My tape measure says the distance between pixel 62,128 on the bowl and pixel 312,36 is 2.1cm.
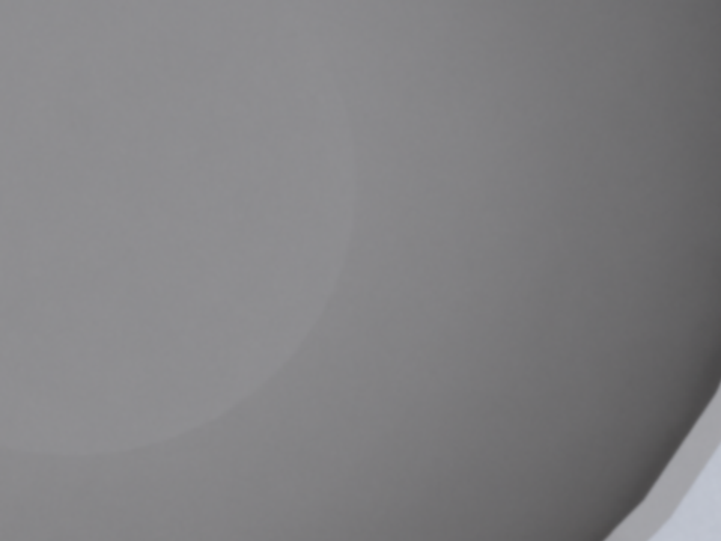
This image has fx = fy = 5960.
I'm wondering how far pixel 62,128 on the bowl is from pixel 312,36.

2.1cm

